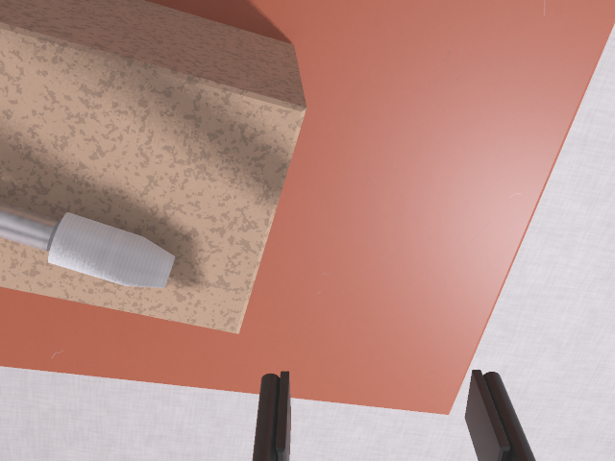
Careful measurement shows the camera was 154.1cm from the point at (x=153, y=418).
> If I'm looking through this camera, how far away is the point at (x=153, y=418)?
154.1cm.
